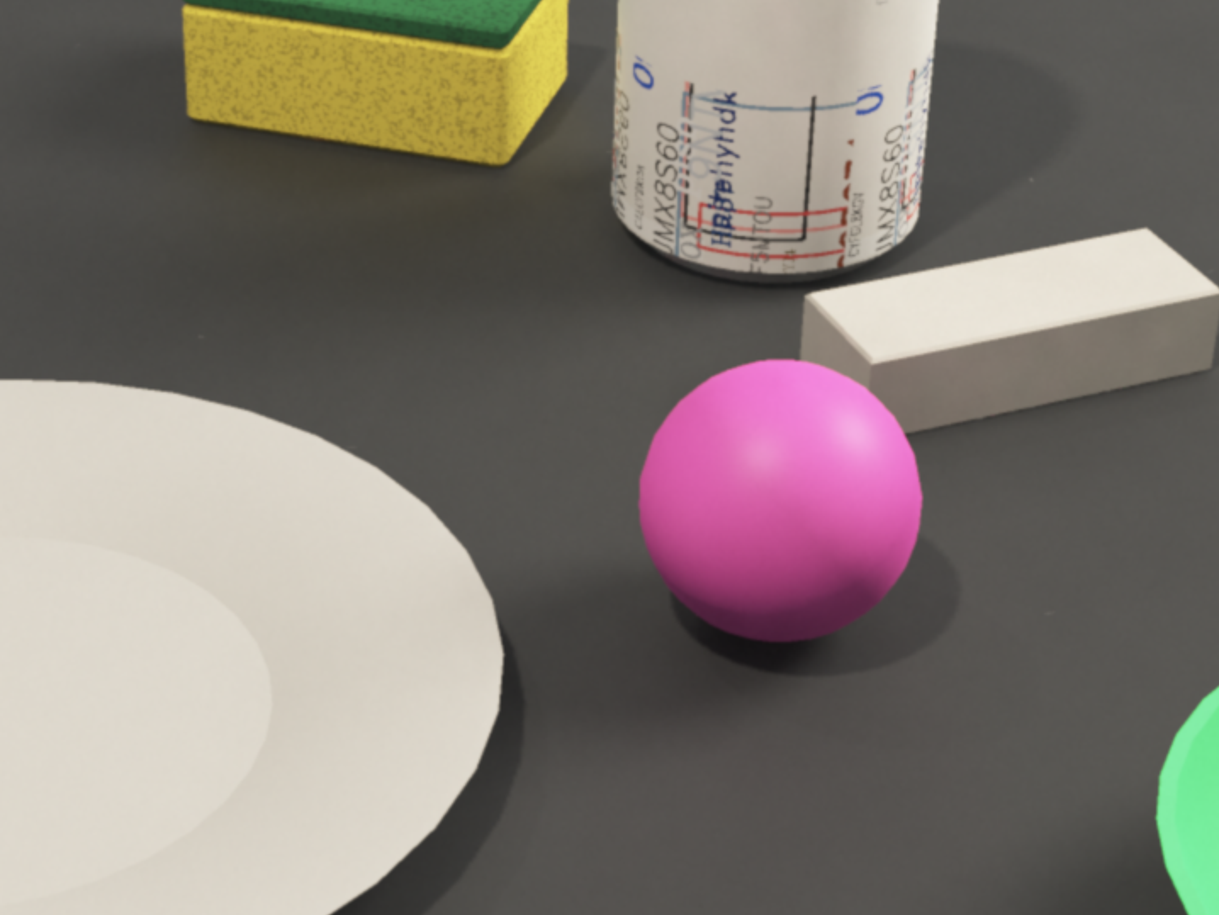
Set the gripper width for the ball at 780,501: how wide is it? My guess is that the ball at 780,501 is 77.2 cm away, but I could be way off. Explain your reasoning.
Distance from the camera: about 60.9 cm
Opposite edges: (640, 500), (921, 500)
Apparent span = 921 - 640 = 281 px
Focal length: about 3080 px
True span = distance from the camera * apparent span / focal length = 60.9 * 281 / 3080 = 5.6 cm
